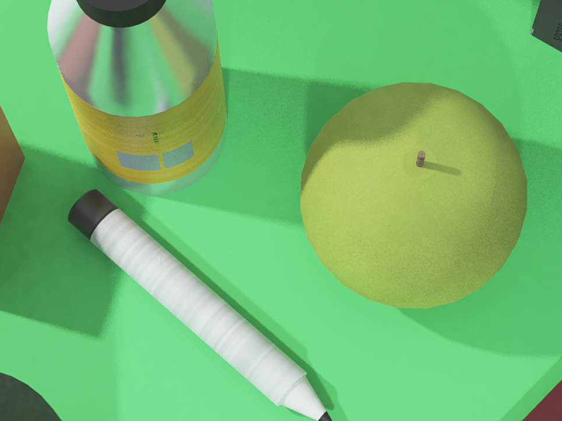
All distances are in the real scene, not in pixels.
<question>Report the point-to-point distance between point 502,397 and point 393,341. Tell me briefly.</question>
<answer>4.4 centimetres</answer>
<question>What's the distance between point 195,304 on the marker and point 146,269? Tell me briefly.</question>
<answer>roughly 2.3 centimetres</answer>
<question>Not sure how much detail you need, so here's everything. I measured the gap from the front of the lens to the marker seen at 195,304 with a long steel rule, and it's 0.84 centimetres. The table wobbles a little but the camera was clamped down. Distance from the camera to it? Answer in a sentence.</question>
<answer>That 0.84 centimetres doesn't fit this picture. I'd estimate 64.3 centimetres.</answer>
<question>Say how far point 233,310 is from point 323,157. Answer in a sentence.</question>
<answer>It comes to 7.2 centimetres.</answer>
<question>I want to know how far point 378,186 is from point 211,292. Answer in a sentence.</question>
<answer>I'd say 8.6 centimetres.</answer>
